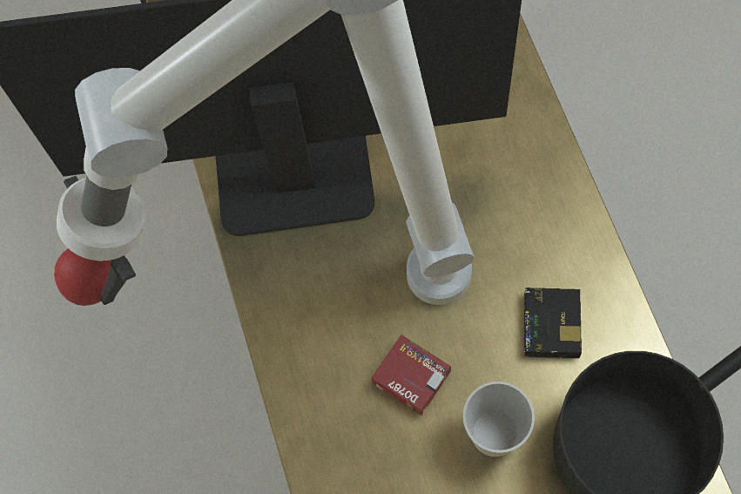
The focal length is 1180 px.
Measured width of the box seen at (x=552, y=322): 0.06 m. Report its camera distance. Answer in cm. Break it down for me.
Real size ≈ 6.0 cm (given)
Opposite edges: (524, 322), (580, 322)
Apparent size = 580 − 524 = 56 px
Depth = focal length × real size / apparent size = 1180 × 6.0 / 56 = 126.4 cm
